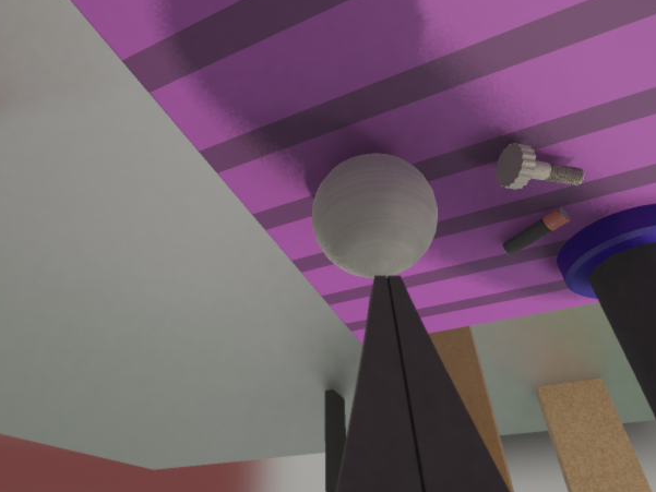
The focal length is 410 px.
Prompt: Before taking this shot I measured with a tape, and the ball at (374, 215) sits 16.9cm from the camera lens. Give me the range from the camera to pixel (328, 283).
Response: about 30.3cm

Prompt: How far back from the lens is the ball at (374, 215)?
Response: 16.9cm

